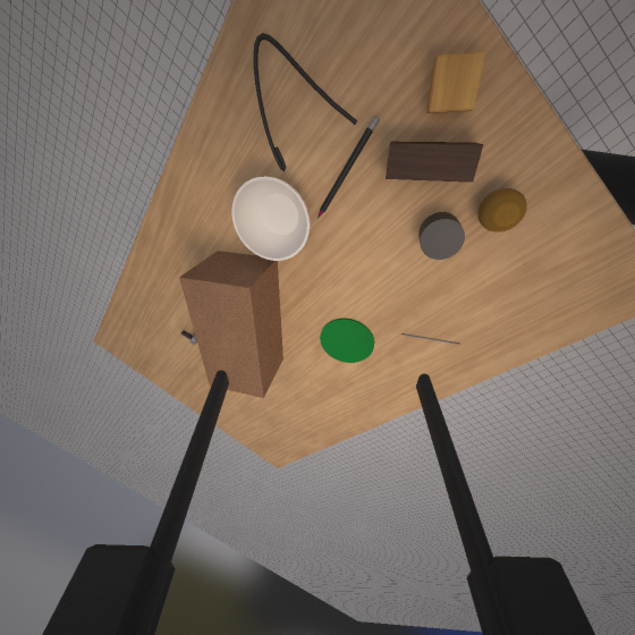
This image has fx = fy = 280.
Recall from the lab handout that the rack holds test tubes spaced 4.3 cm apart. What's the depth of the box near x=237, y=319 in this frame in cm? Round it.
37 cm.
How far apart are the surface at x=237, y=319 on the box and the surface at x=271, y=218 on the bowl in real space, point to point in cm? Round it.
14 cm.
